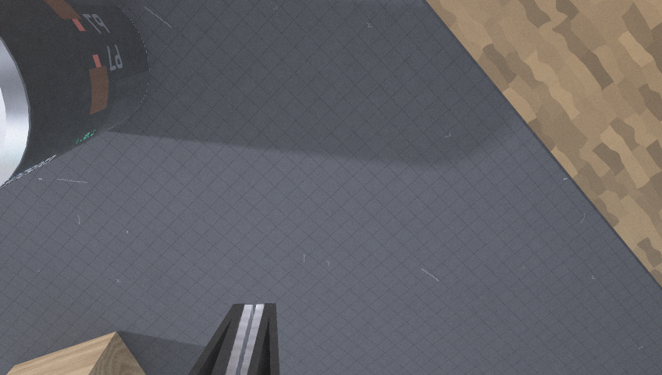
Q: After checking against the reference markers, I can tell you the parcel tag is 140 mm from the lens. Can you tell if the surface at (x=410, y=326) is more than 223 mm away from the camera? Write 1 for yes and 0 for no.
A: 1
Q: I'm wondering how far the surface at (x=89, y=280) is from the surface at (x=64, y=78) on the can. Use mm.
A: 170 mm.
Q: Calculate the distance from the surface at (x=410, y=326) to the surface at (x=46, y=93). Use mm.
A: 247 mm.
